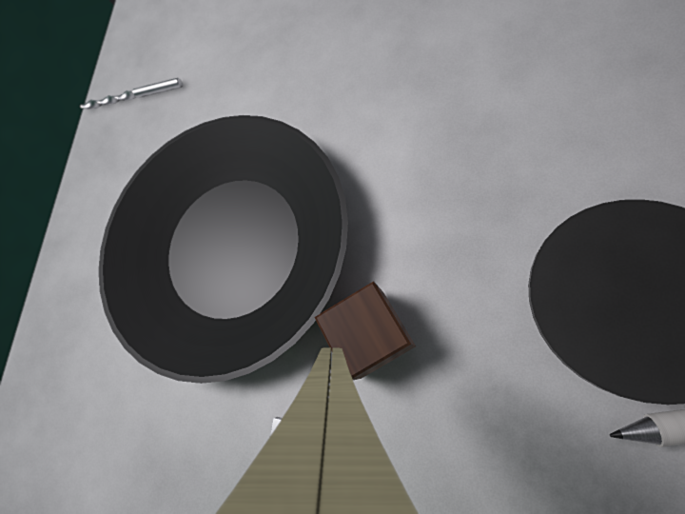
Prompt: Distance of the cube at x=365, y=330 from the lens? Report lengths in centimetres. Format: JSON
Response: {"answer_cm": 16}

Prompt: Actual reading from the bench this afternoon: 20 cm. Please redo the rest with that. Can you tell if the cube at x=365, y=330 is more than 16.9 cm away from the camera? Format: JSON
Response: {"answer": true}

